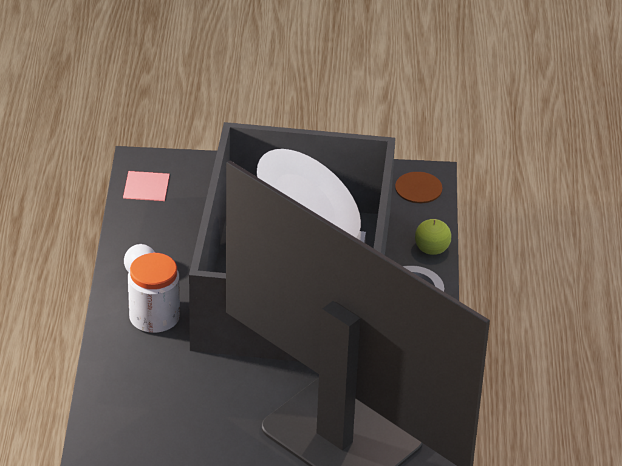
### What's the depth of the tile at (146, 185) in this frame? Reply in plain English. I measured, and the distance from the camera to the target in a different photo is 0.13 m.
About 3.83 m from the camera.

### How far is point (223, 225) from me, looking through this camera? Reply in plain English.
Depth: 3.75 m.

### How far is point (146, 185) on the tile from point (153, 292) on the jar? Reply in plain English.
It comes to 0.4 m.

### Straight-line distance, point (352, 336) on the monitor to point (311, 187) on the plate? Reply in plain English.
It's about 0.49 m.

